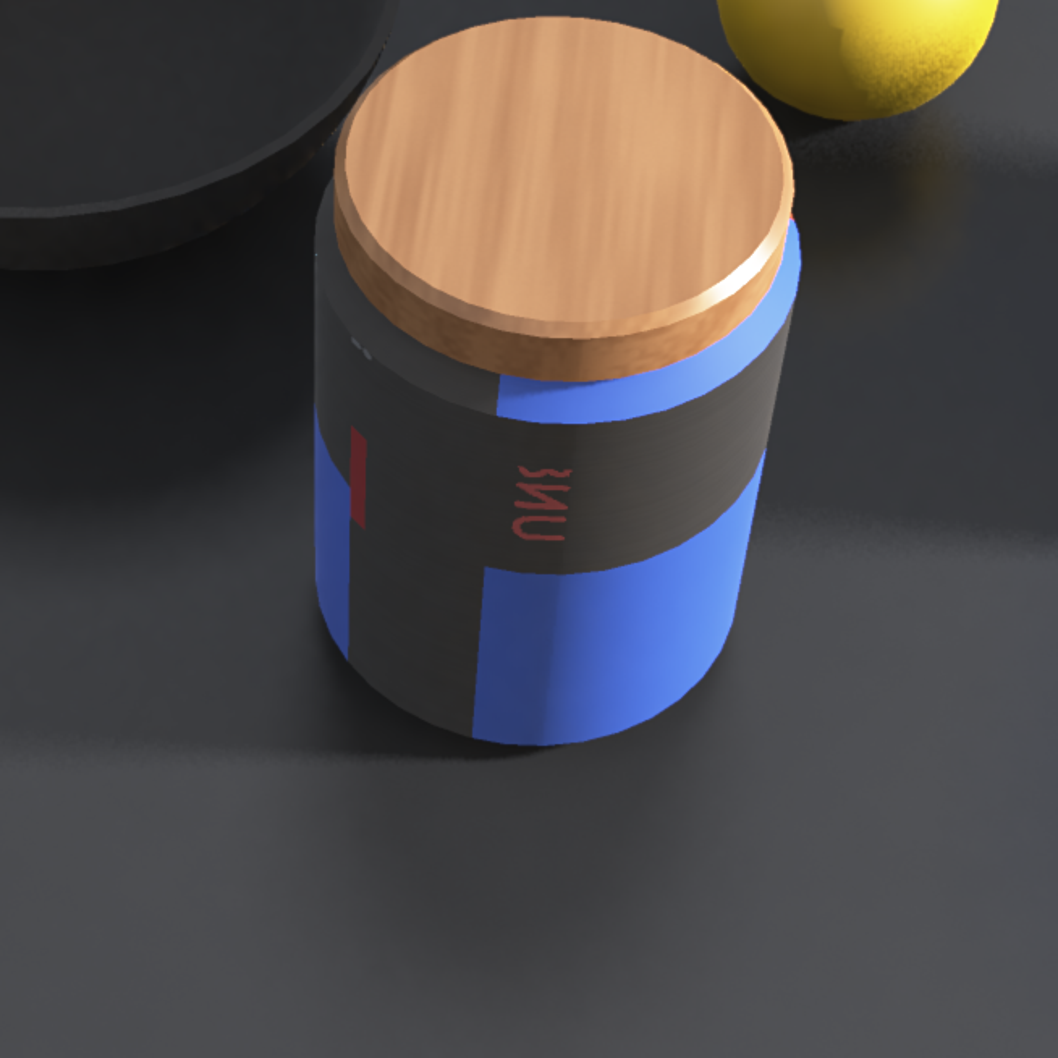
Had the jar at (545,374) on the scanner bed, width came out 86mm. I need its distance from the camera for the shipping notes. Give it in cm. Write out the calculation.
True size ~ 8.6 cm (your figure)
Edge pixels: (314, 380), (778, 380)
Size in the image = 778 - 314 = 464 px
Focal length ~ 2740 px
Depth = focal length * true size / size in the image = 2740 * 8.6 / 464 = 50.8 cm
